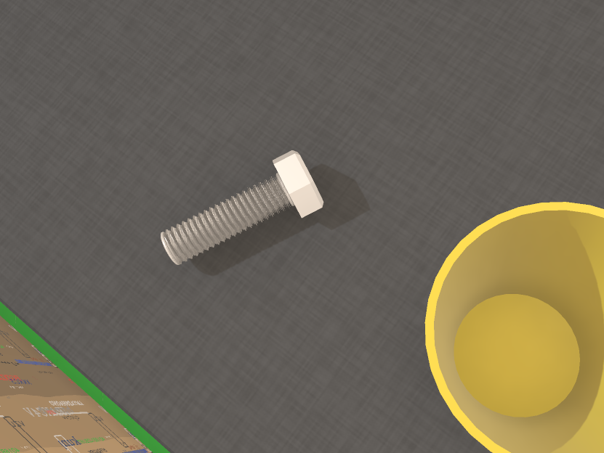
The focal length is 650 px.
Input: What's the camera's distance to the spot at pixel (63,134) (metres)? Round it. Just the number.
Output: 0.39
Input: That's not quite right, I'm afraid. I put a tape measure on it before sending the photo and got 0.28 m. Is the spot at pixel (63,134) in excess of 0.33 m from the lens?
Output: nope
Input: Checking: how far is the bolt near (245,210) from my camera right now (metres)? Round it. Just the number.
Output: 0.24
